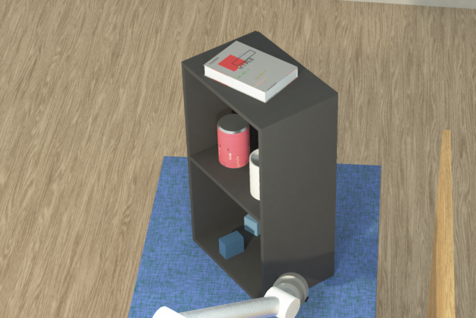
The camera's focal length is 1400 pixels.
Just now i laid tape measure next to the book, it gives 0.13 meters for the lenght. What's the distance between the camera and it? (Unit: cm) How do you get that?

Real size = 13.0 cm (your figure)
Edges: (214, 56), (285, 86)
Size in pixels = sqrt((285 - 214)^2 + (86 - 56)^2) = 77 px
Depth = focal length * real size / size in pixels = 1400 * 13.0 / 77 = 236.4 cm
